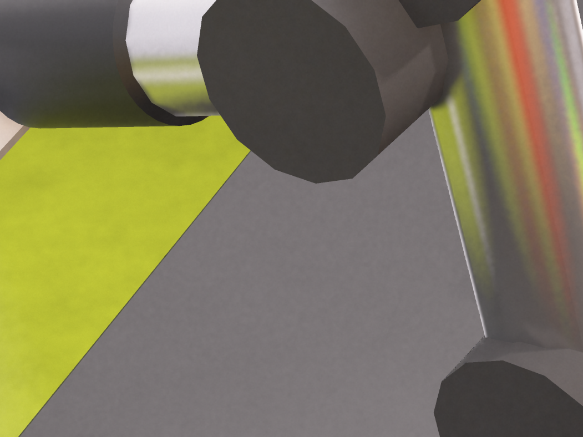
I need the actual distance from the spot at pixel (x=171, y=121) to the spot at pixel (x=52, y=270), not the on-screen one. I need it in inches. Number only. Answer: 56.2
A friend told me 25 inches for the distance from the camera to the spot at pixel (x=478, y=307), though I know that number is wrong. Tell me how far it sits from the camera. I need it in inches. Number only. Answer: 27.1
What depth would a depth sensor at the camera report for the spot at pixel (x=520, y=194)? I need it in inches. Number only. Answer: 25.5
